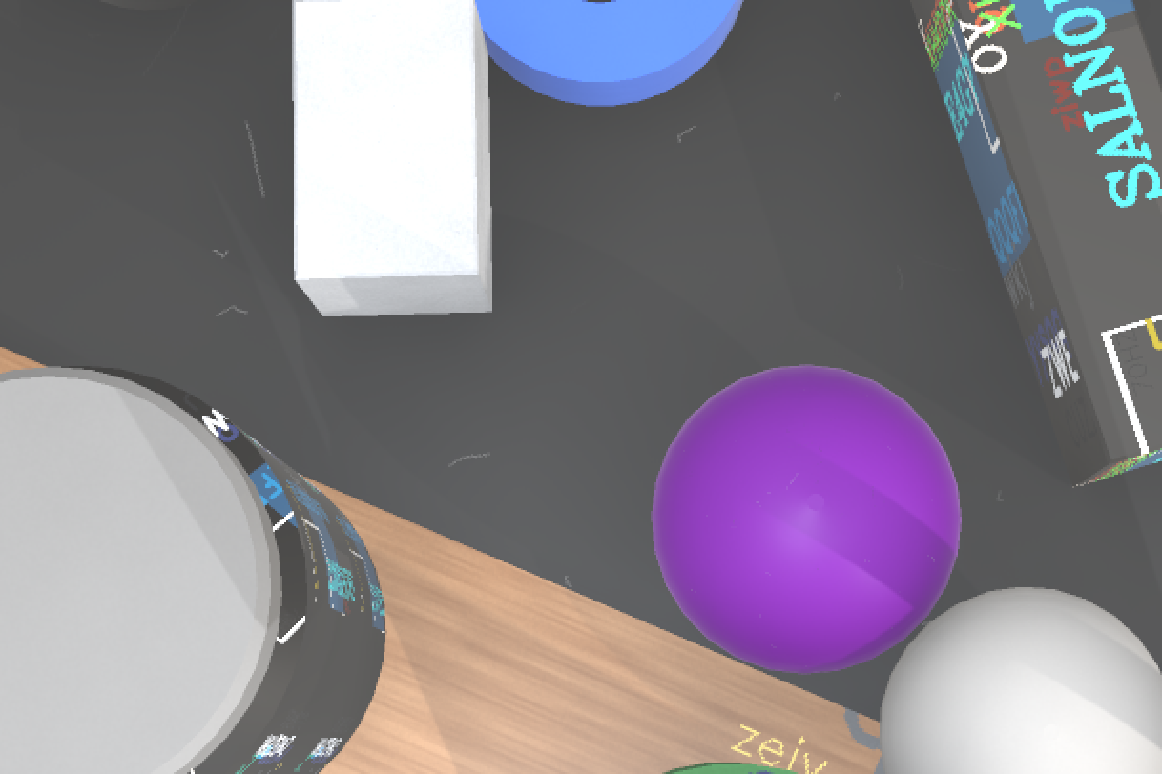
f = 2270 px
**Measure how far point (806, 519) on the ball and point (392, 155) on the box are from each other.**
About 0.122 meters

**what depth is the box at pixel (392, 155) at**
About 0.491 meters

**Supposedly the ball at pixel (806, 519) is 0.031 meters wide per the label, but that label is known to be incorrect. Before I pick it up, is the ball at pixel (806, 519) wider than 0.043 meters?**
Yes

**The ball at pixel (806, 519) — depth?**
About 0.457 meters

